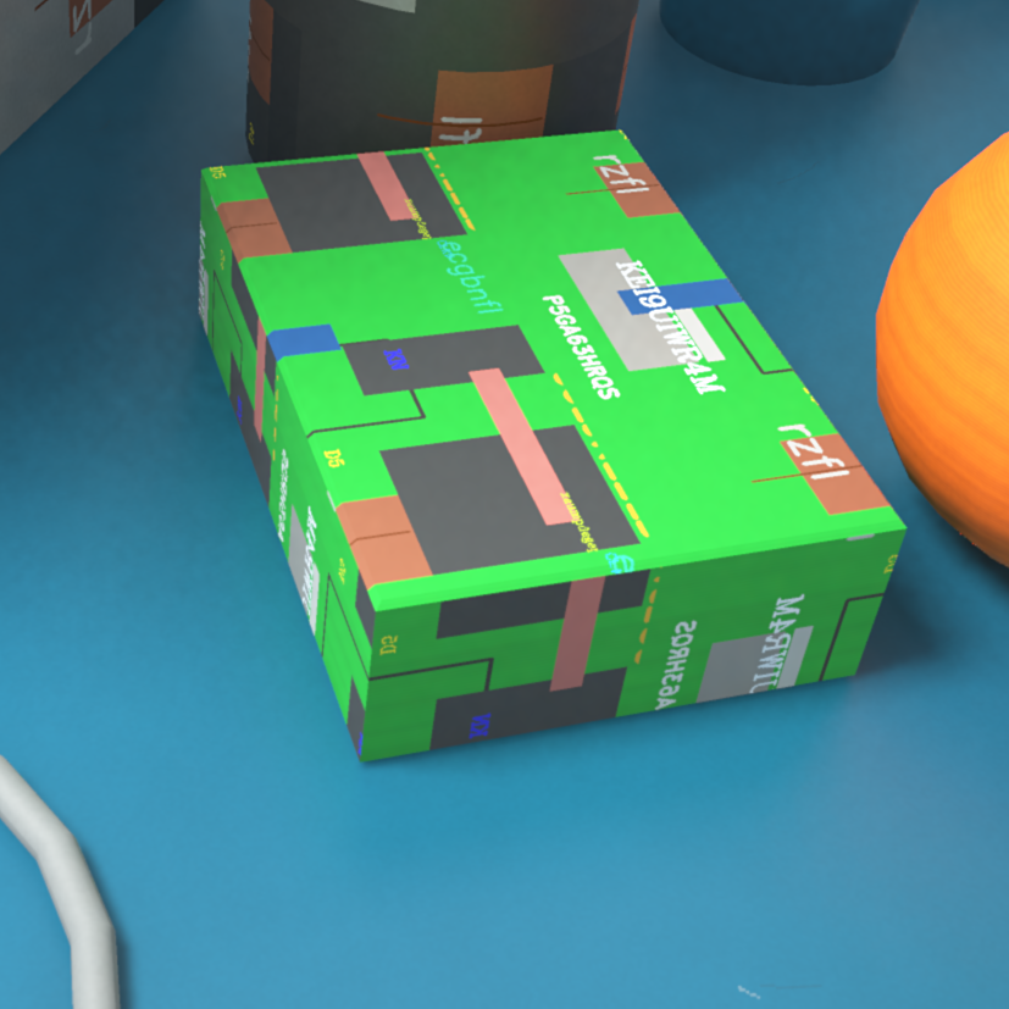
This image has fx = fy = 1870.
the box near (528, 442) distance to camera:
23 cm
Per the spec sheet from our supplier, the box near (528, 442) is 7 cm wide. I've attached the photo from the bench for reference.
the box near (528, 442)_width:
7 cm
